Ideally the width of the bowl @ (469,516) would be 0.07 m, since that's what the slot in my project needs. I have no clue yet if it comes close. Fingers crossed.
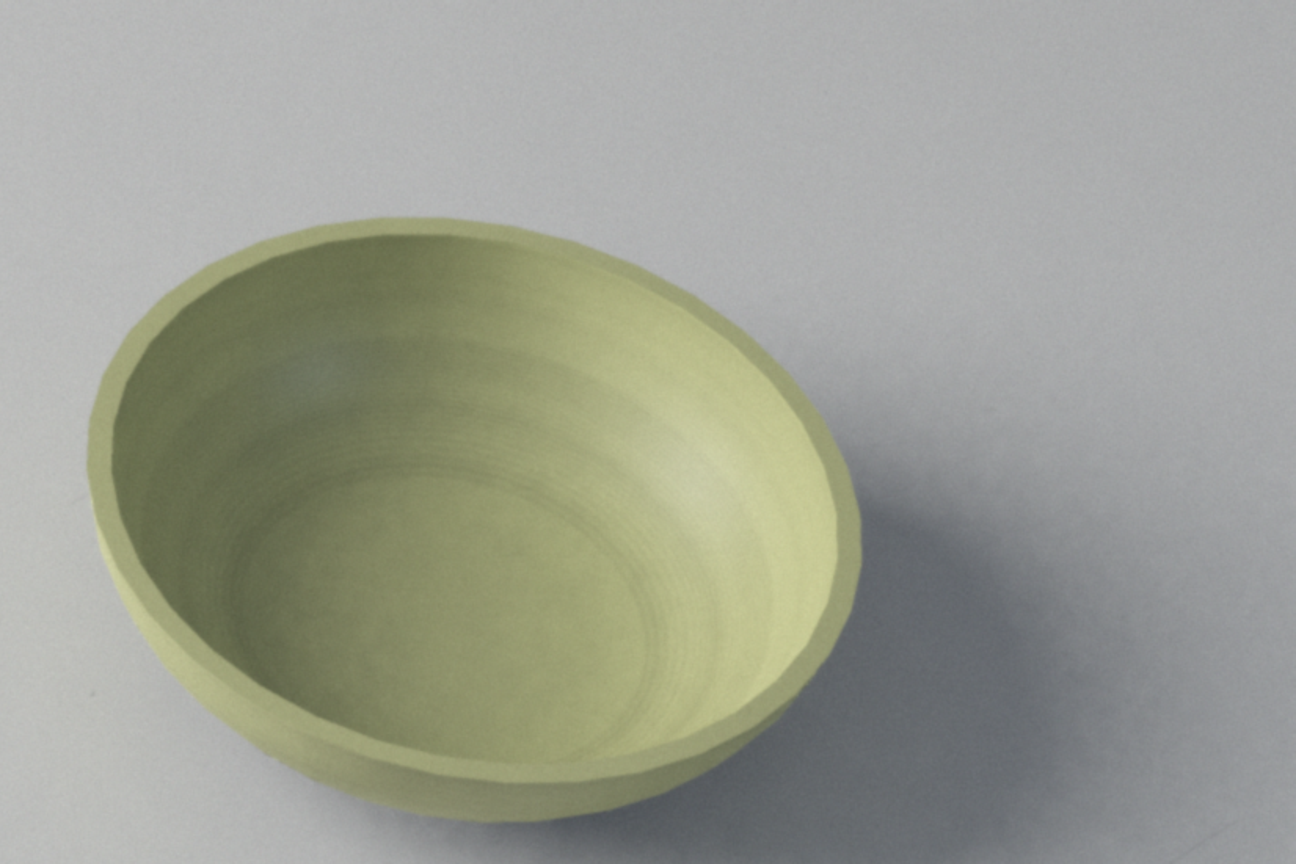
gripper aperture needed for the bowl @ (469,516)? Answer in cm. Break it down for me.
Distance from the camera ≈ 116.8 cm
Edges: (94, 519), (859, 519)
Span in the image = 859 - 94 = 765 px
Focal length ≈ 9700 px
Physical span = distance from the camera × span in the image / focal length = 116.8 × 765 / 9700 = 9.2 cm
